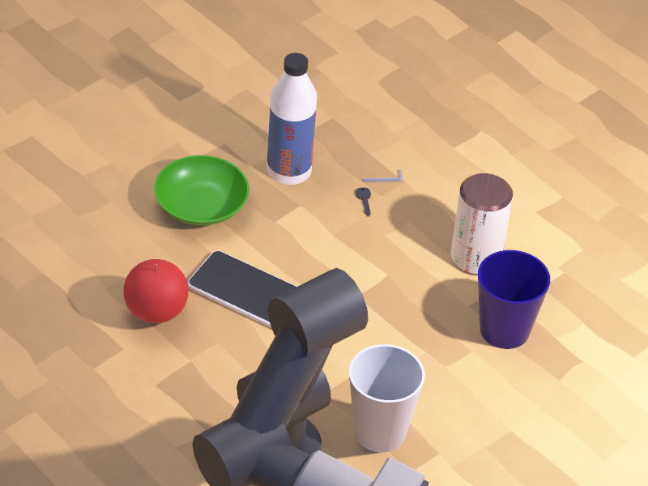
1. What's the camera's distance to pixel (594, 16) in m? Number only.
3.21
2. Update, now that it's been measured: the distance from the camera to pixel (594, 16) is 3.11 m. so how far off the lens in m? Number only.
3.11
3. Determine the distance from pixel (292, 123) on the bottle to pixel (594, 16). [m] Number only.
0.56
